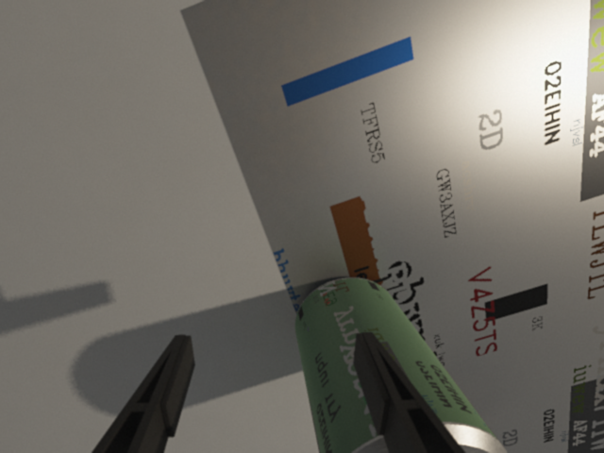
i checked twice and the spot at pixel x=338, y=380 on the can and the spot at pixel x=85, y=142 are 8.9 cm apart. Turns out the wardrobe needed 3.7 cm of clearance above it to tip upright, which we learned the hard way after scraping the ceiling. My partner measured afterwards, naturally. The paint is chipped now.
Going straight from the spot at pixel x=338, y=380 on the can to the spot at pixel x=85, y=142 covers 8.9 cm.
